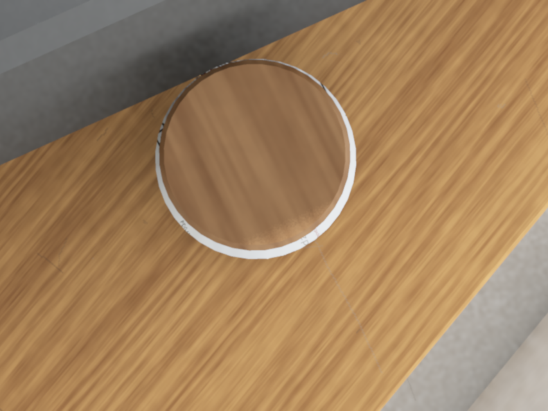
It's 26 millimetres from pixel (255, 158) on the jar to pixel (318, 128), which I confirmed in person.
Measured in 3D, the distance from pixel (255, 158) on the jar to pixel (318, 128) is 26 millimetres.
